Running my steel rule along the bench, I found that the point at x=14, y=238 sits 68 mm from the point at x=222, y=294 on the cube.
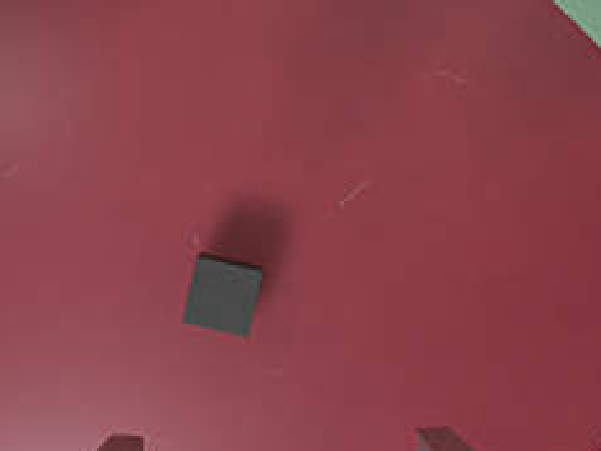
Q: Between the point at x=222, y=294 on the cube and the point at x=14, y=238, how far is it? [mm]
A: 68
